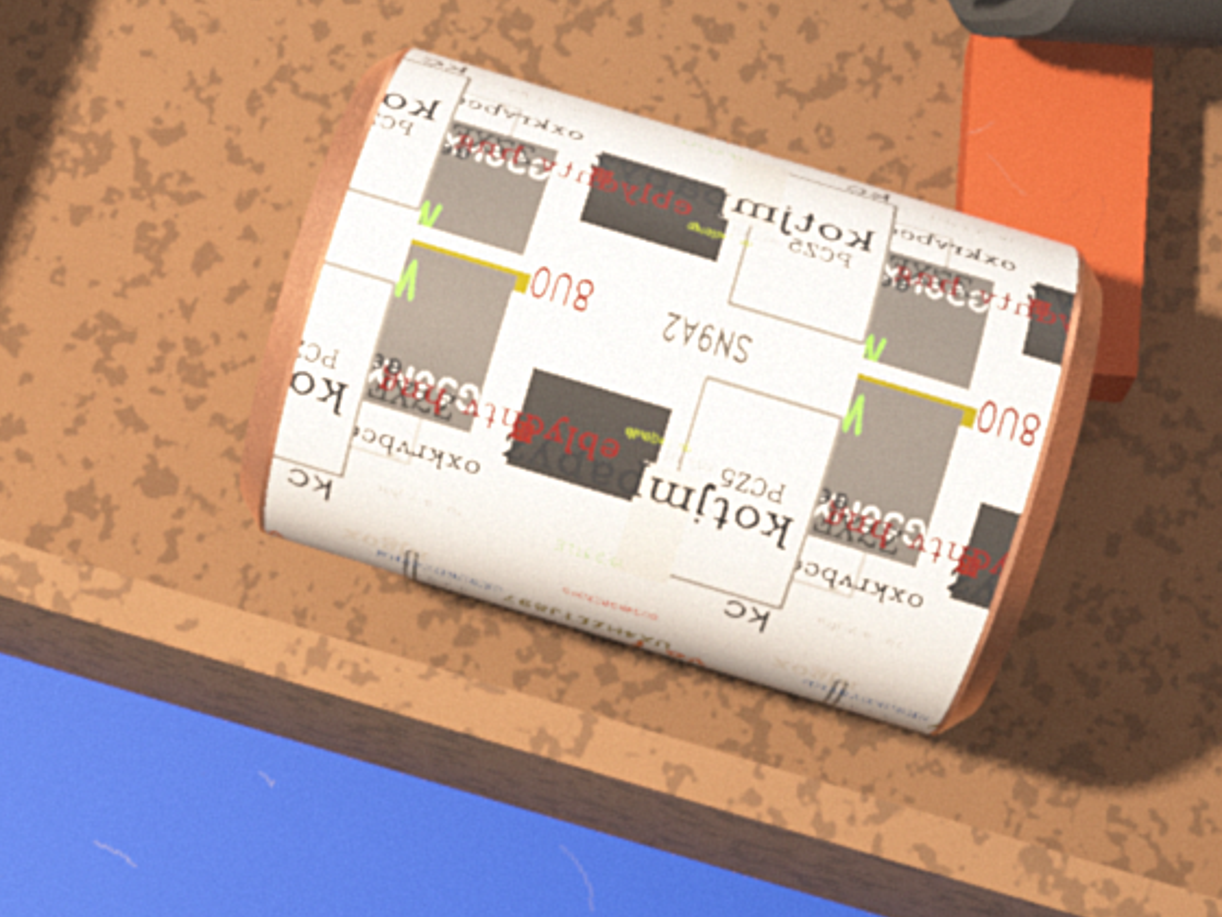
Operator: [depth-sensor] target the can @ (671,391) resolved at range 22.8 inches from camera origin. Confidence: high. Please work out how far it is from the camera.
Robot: 22.8 inches.
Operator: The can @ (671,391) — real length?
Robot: 5.5 inches.
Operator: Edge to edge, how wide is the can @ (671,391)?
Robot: 3.6 inches.
